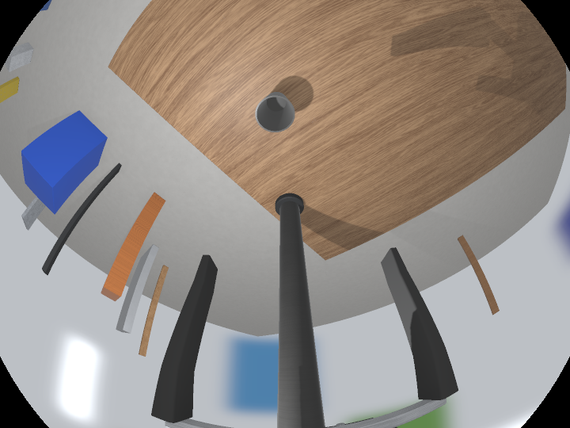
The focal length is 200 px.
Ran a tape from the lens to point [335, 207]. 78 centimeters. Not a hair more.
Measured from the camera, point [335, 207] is 78 centimeters away.
